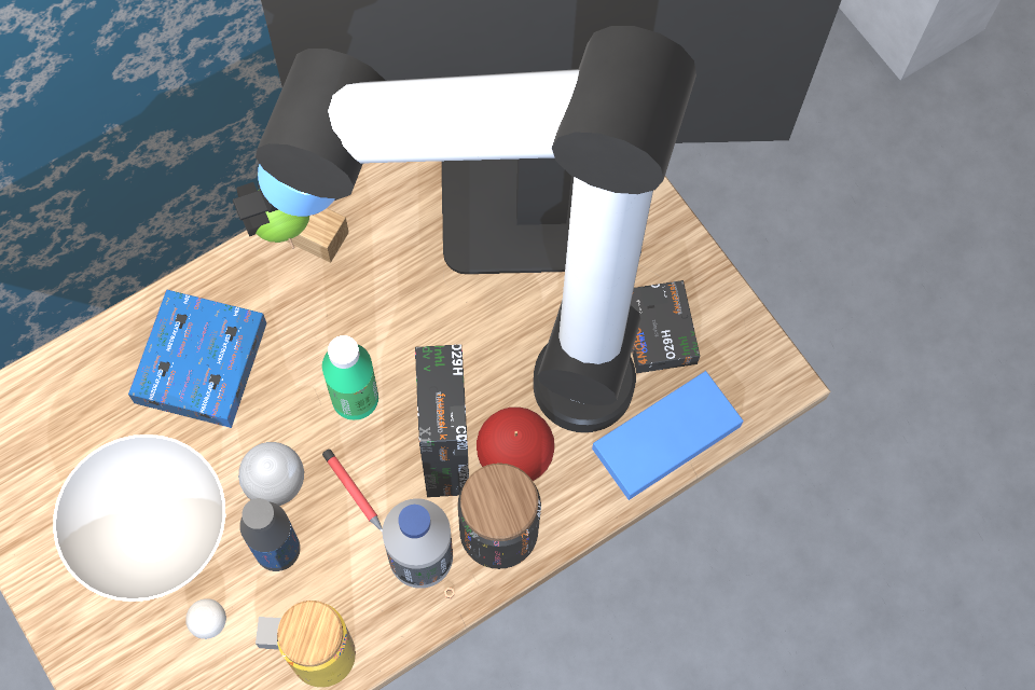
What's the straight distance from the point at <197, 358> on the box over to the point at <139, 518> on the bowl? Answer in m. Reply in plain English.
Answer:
My estimate is 0.18 m.
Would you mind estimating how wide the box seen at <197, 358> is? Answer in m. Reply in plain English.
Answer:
0.11 m
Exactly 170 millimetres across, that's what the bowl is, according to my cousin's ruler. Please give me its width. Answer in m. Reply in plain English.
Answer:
0.17 m
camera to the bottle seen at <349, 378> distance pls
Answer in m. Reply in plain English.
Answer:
That's 1.56 m.
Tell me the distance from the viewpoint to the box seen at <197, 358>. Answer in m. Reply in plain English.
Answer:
The depth is 1.66 m.
